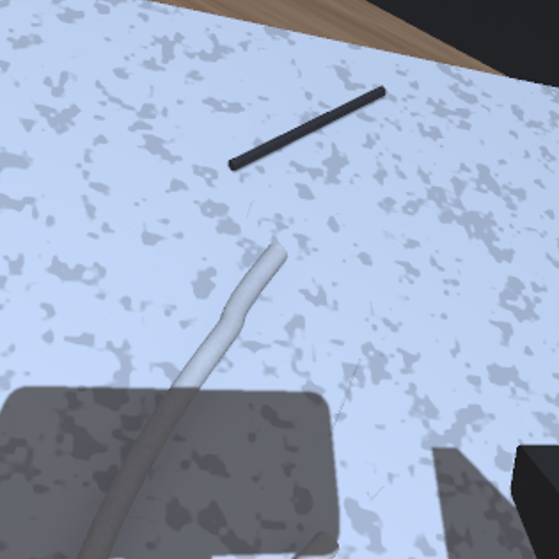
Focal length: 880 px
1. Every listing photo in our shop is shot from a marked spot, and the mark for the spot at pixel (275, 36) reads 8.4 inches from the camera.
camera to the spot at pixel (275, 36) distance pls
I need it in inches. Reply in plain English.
Measured from the camera, the spot at pixel (275, 36) is 8.4 inches away.
